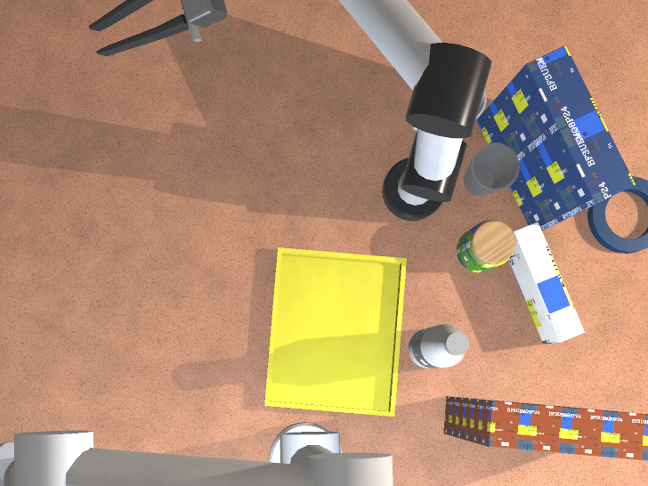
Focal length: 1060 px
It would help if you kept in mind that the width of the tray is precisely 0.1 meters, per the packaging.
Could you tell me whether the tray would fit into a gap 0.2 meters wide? yes
